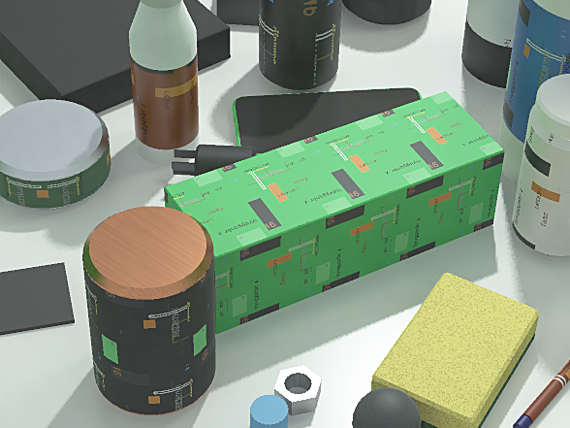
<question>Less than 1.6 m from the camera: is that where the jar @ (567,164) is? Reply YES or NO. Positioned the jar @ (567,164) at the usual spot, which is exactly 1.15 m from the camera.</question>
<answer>YES</answer>
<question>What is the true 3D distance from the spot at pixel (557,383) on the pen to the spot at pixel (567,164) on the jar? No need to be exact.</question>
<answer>Straight line: 0.17 m.</answer>
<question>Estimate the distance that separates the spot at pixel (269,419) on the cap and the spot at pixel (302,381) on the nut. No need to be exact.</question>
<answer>It comes to 0.06 m.</answer>
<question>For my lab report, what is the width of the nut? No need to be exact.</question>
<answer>0.03 m</answer>
